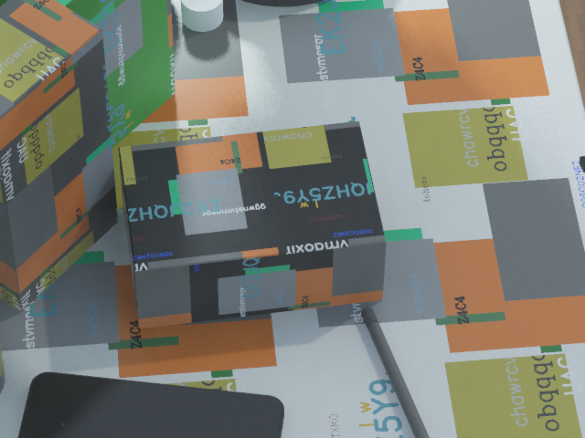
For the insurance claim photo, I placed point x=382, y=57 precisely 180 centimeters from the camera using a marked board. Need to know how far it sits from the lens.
180 centimeters.
